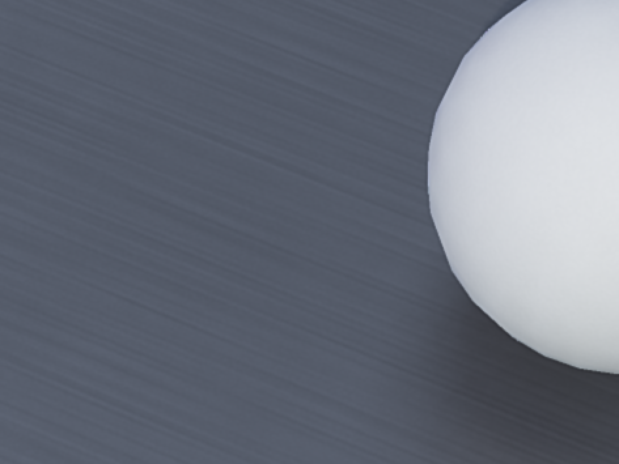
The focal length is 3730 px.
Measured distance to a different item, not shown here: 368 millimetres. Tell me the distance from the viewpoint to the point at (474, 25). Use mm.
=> 682 millimetres
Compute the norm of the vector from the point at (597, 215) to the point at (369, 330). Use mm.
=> 67 millimetres
